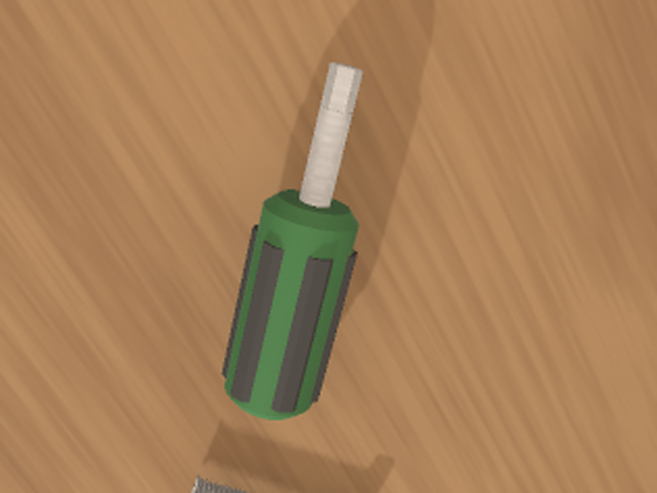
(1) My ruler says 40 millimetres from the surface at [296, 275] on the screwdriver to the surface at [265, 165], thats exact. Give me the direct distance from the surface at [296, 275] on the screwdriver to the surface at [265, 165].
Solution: 40 millimetres.
